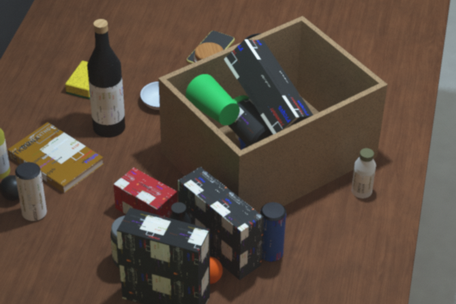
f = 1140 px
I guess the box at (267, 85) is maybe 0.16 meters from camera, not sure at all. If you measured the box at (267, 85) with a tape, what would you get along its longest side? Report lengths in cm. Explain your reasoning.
Distance ≈ 241.3 cm
Endpoints: (240, 44), (293, 124)
Apparent size = √((293 − 240)² + (124 − 44)²) = 96 px
Actual size = distance × apparent size ÷ focal length = 241.3 × 96 ÷ 1140 = 20.3 cm
